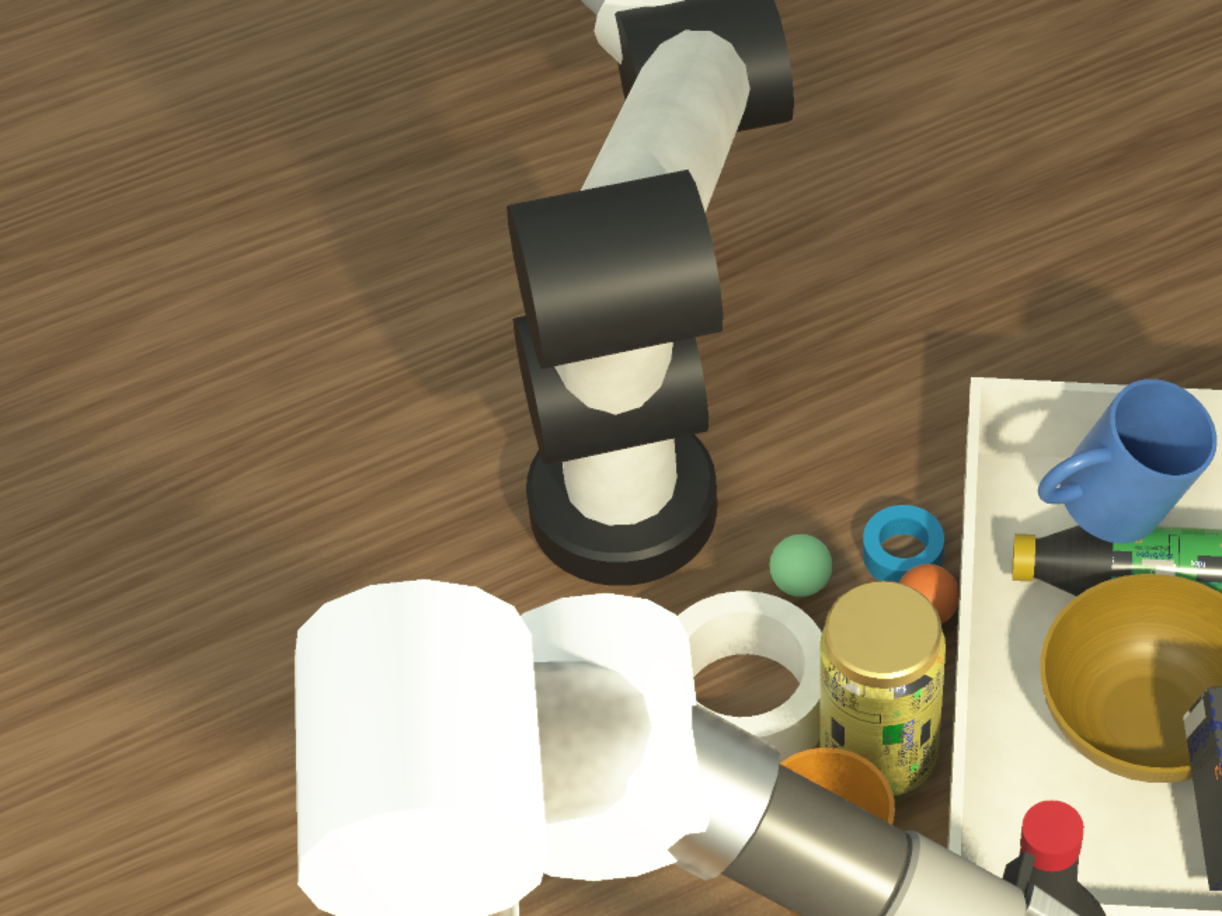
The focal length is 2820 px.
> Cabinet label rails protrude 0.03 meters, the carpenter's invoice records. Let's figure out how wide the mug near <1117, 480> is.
0.07 meters
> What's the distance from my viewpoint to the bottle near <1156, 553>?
1.76 meters
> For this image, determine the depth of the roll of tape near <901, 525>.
1.82 meters
